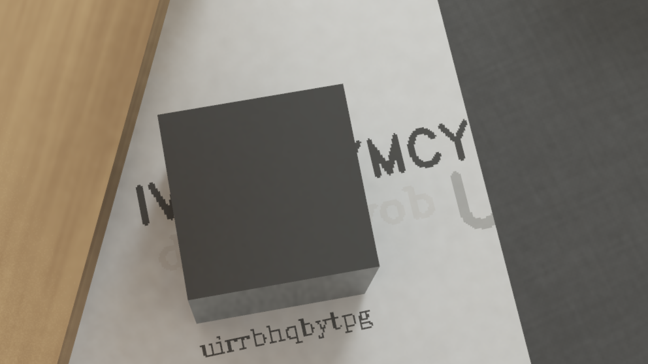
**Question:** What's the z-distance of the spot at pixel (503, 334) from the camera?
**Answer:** 28.5 centimeters

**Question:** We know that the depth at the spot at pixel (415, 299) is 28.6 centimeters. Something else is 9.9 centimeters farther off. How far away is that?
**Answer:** 38.5 centimeters

